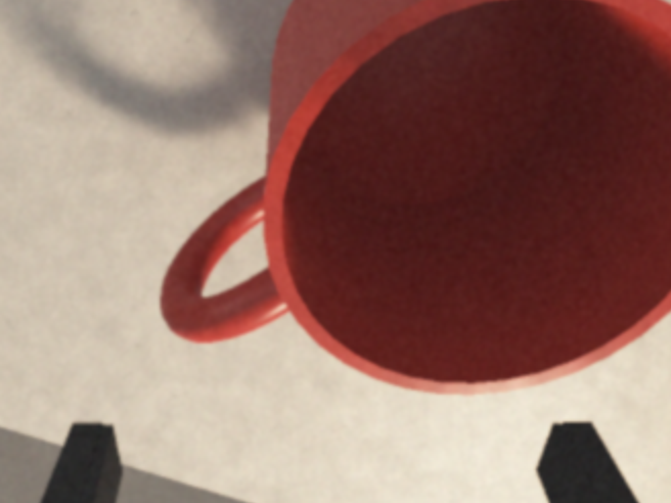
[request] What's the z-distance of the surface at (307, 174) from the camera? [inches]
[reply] Around 6.6 inches.
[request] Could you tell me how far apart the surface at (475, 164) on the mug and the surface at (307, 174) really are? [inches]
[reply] Around 1.9 inches.
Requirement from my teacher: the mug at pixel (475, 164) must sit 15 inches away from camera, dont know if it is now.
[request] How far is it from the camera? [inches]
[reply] Around 7.2 inches.
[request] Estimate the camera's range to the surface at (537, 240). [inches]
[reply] Around 6.1 inches.
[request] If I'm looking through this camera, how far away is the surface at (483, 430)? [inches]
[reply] Around 9.7 inches.
